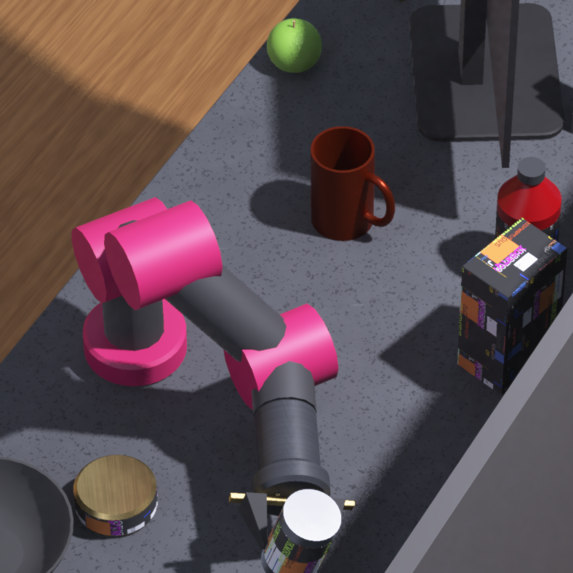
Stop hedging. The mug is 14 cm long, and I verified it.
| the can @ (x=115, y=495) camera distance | 355 cm |
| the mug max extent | 14 cm |
